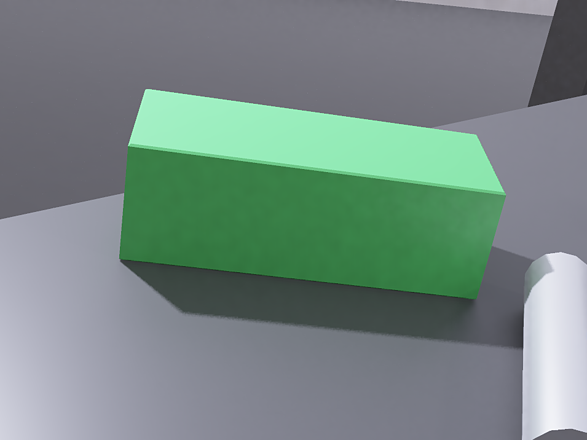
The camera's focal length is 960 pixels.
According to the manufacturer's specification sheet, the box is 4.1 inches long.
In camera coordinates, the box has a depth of 10.4 inches.
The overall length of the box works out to 4.1 inches.
